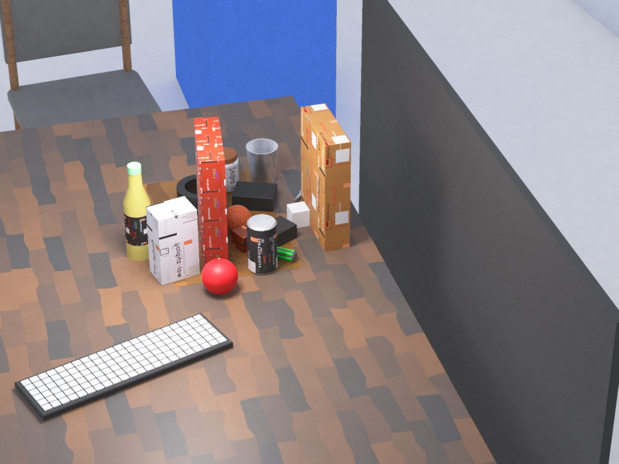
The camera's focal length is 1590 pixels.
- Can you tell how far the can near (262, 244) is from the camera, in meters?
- I'd estimate 3.49 metres.
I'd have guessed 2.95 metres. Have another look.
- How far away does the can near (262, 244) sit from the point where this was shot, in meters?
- Close to 3.49 metres.
